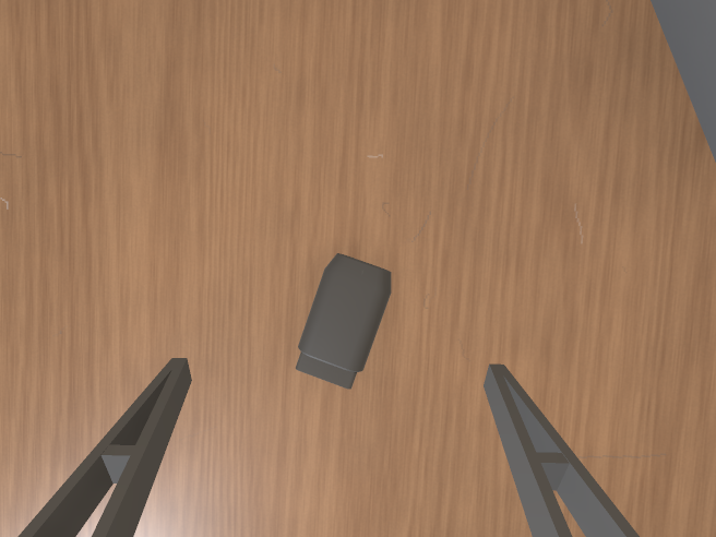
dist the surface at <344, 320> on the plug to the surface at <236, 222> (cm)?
5
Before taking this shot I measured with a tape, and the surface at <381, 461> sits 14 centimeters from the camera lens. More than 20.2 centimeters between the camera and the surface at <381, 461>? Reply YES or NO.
NO
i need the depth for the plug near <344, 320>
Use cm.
12.7
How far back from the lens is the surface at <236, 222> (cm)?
13.8
